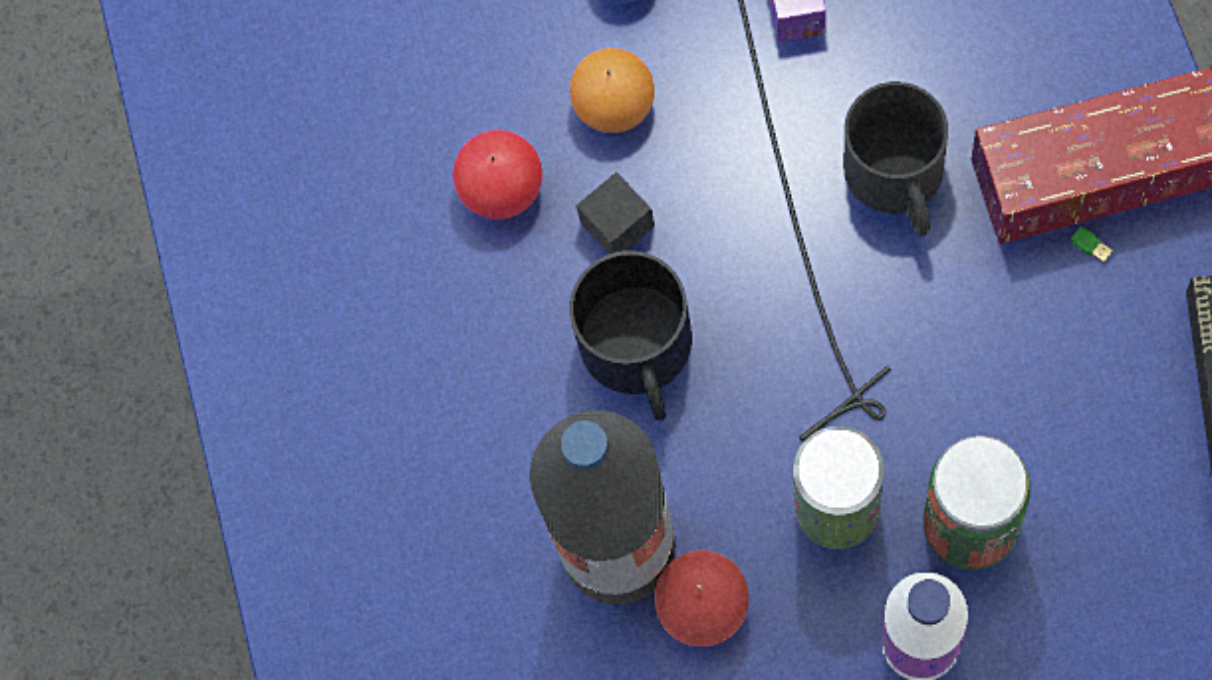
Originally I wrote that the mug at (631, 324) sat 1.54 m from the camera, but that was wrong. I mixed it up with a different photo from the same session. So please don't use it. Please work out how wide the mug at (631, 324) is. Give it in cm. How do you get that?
Distance ≈ 197.0 cm
Opposite edges: (569, 304), (689, 351)
Span in pixels = √((689 - 569)² + (351 - 304)²) = 129 px
Focal length ≈ 2550 px
Physical span = distance × span in pixels / focal length = 197.0 × 129 / 2550 = 10.0 cm
